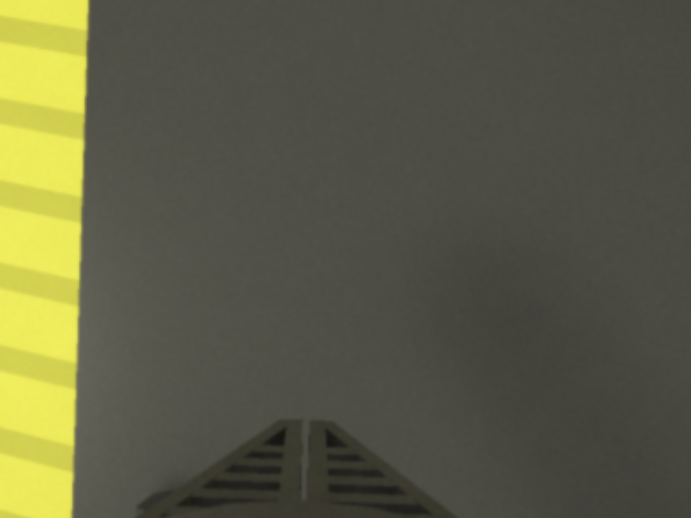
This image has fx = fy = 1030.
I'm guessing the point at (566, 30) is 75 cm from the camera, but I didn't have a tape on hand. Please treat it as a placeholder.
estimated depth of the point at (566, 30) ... 43 cm
